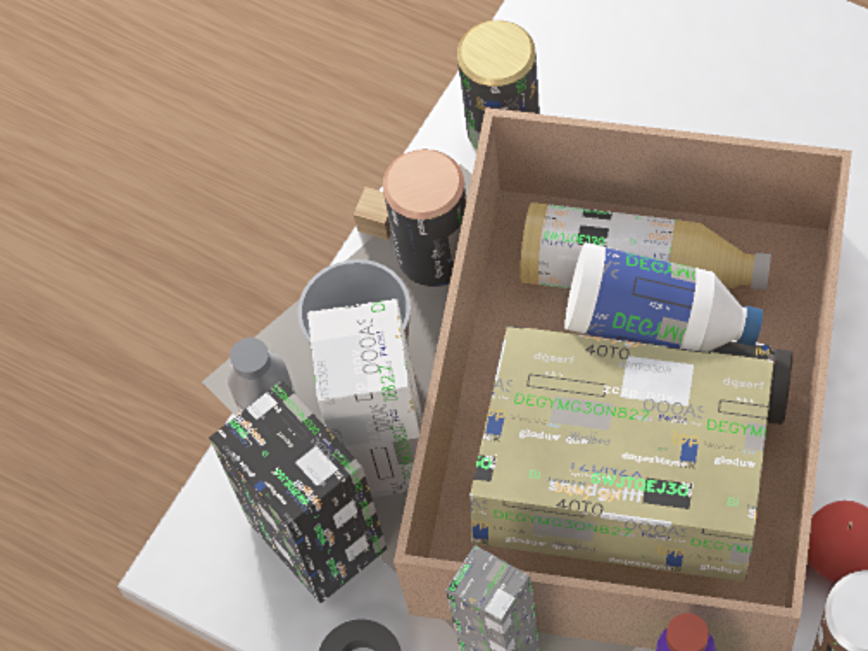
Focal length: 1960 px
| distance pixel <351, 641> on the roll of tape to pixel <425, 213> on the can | 0.34 meters |
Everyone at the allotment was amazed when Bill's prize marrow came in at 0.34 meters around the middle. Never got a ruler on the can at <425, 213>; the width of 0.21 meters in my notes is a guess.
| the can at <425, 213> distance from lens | 1.56 meters |
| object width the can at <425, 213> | 0.06 meters |
